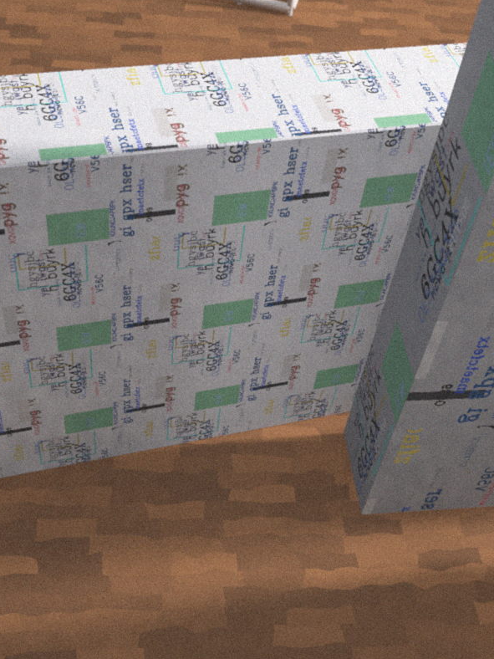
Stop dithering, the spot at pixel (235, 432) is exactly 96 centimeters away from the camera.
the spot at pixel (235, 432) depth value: 96 centimeters
